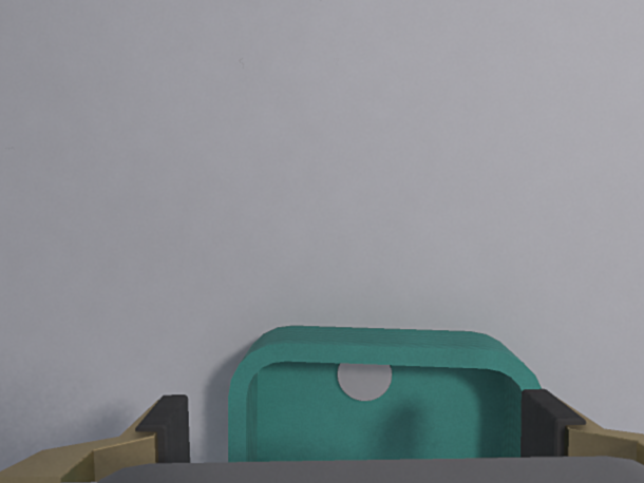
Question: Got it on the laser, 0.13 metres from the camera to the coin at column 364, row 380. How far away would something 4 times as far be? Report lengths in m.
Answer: 0.52 metres

